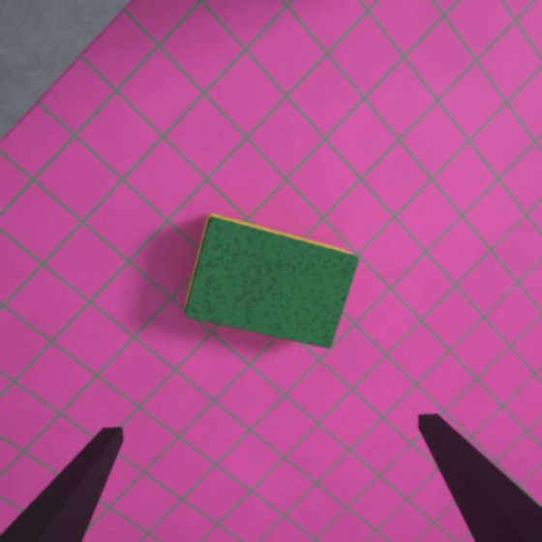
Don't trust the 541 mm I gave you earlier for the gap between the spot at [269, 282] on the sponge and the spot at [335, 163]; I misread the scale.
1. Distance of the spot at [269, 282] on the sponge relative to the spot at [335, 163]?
Somewhere around 90 mm.
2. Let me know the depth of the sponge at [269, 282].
Somewhere near 254 mm.
